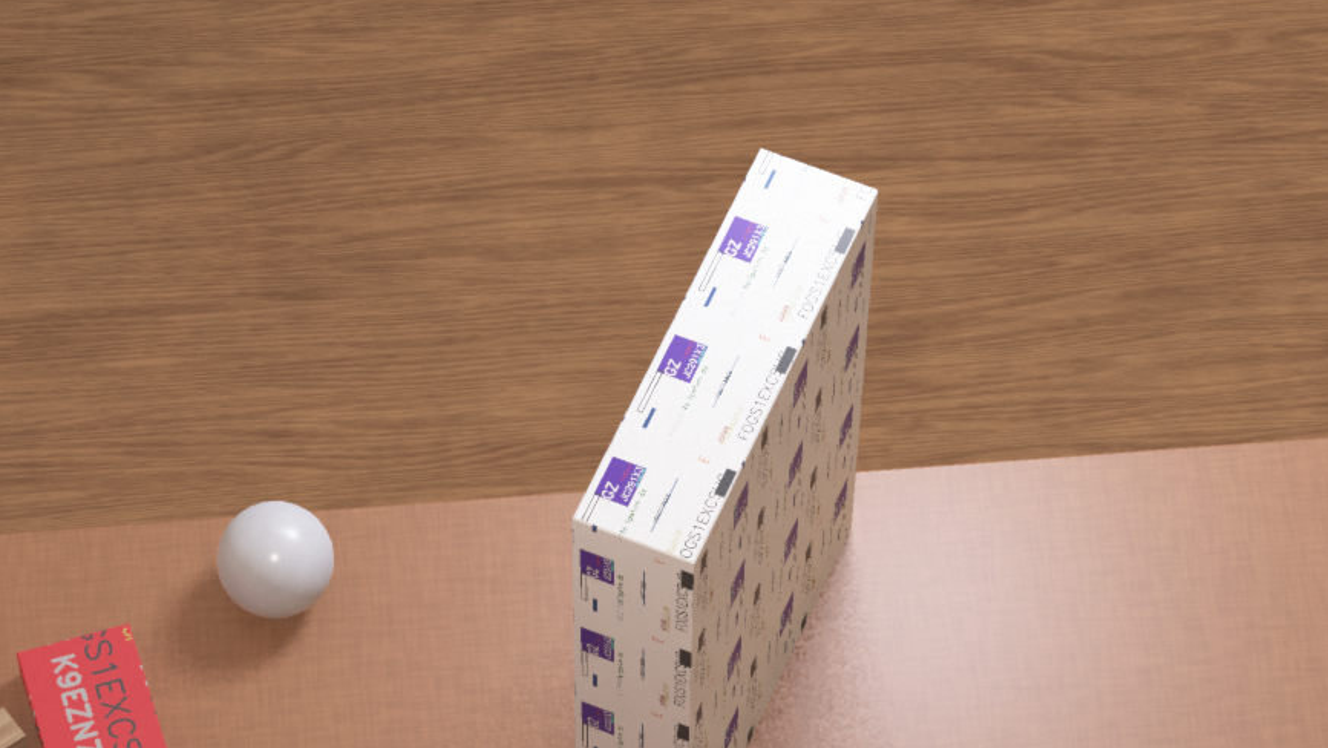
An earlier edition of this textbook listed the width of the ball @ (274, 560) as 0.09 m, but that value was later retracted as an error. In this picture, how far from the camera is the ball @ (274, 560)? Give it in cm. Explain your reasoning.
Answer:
Actual span ≈ 5.6 cm
Edges: (216, 559), (333, 559)
Span in pixels = 333 - 216 = 117 px
Focal length ≈ 5140 px
Distance = focal length * actual span / span in pixels = 5140 * 5.6 / 117 = 246.0 cm
